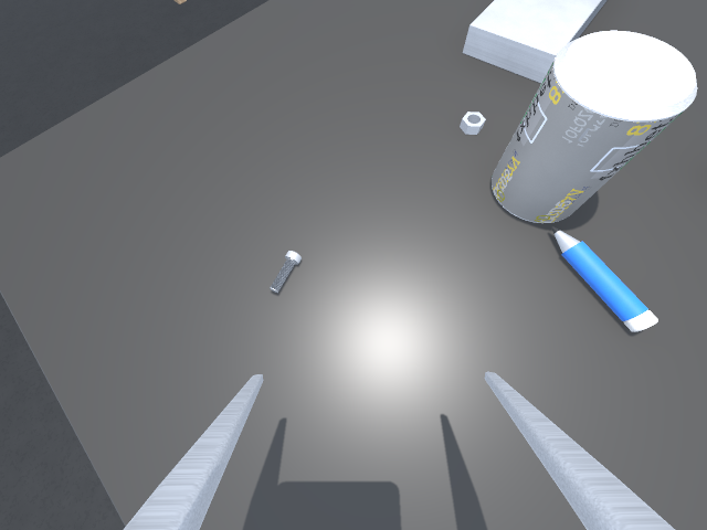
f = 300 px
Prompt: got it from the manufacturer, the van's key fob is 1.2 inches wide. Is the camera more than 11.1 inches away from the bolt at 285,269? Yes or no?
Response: No

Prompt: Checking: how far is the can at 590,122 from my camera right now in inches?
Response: About 6.7 inches

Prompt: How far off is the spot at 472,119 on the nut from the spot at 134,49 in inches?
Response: About 76.3 inches

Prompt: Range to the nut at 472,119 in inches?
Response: About 11.9 inches

